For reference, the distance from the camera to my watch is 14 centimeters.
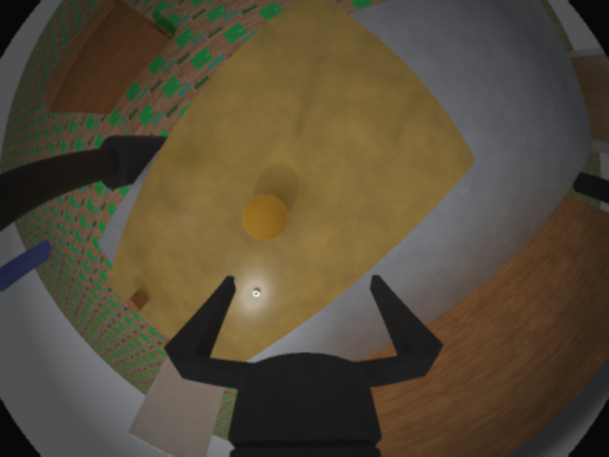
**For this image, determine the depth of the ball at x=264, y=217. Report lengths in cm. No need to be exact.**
The camera is 23 centimeters from the ball at x=264, y=217.

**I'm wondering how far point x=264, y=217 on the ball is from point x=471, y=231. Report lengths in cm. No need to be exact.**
Roughly 33 centimeters.

